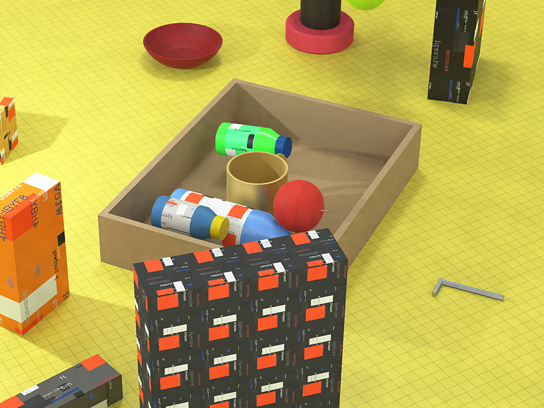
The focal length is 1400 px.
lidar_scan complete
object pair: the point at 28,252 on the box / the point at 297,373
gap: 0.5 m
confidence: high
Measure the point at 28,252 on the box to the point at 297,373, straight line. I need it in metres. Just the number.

0.5

